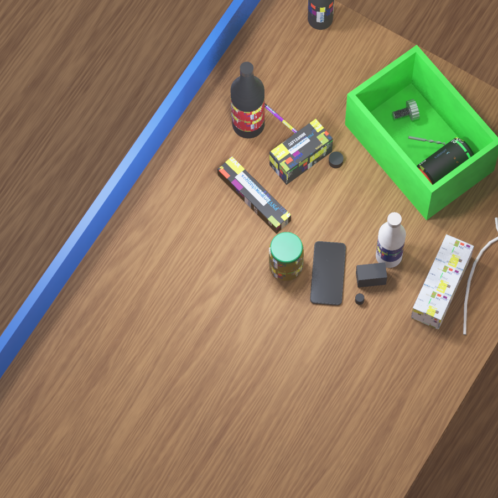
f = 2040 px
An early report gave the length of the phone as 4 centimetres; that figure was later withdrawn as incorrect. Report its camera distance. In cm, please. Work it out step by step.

Real span ≈ 14.7 cm
Endpoints: (325, 304), (330, 242)
Span in the image = √((330 − 325)² + (304 − 242)²) = 62 px
Distance = focal length × real span ÷ span in the image = 2040 × 14.7 ÷ 62 = 483.7 cm
